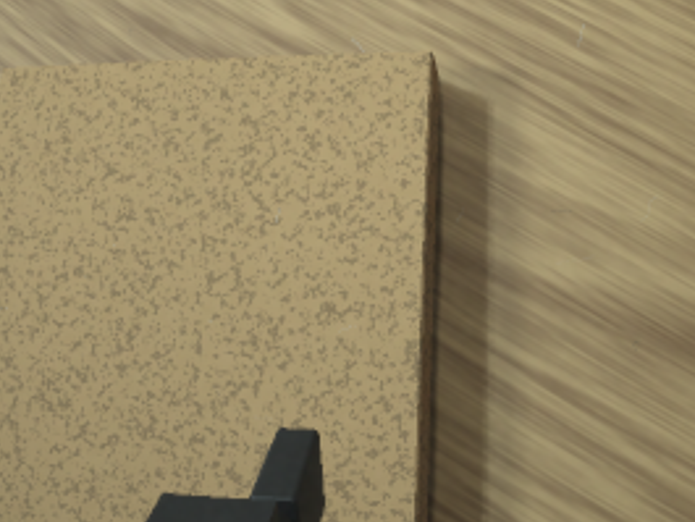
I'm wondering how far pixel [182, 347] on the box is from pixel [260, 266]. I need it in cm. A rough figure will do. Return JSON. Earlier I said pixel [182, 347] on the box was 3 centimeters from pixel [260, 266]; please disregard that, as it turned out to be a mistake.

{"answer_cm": 4}

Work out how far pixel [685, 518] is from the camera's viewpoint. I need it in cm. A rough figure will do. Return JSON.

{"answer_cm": 25}

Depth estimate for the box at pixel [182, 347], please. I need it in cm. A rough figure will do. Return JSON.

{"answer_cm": 27}

